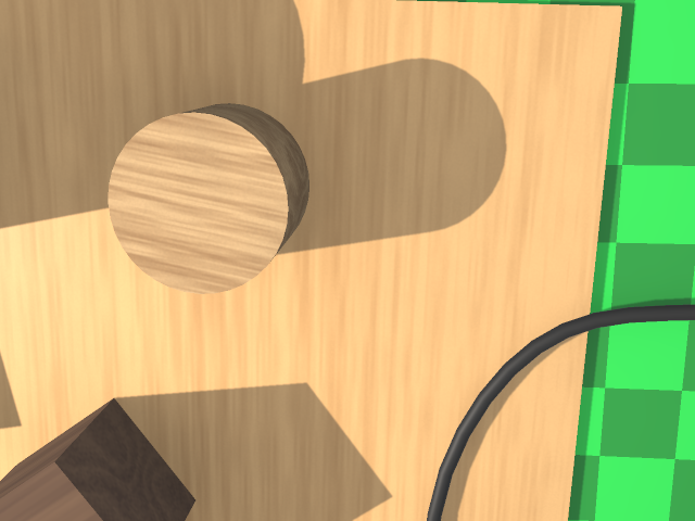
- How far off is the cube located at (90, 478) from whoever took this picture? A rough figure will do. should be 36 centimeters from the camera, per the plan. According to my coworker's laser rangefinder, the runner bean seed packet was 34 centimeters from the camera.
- about 26 centimeters
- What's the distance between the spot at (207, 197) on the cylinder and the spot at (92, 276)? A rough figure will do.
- about 8 centimeters
